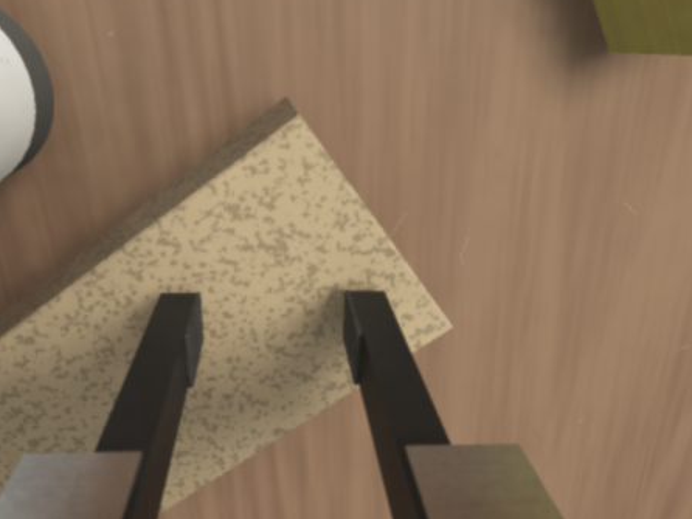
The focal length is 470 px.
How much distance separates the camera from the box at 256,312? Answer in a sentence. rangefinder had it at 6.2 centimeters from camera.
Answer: The depth of the box at 256,312 is 6.2 centimeters.
